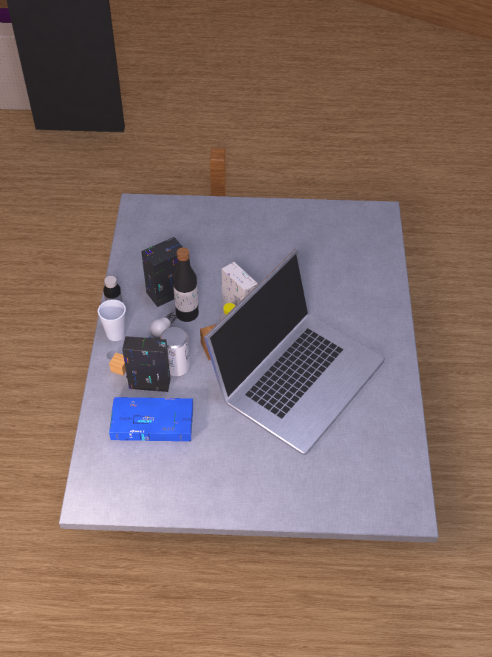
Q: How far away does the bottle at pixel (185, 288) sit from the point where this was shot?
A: 2.1 m.
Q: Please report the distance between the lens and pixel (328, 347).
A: Looks like 2.14 m.
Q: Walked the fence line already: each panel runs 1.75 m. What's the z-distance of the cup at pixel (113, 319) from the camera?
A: It's about 2.17 m away.
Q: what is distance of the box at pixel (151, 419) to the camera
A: Depth: 1.98 m.
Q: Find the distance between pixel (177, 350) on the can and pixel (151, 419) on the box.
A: About 0.17 m apart.
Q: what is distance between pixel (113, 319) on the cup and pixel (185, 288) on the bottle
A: 0.22 m
